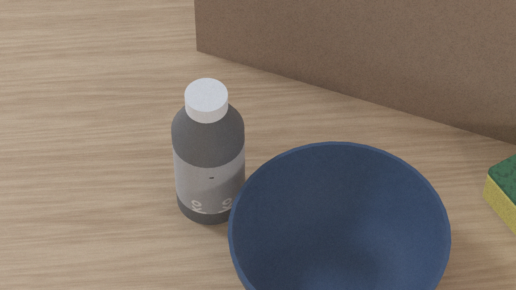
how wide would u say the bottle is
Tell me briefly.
My estimate is 2 in.
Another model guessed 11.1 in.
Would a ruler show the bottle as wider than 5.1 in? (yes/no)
no
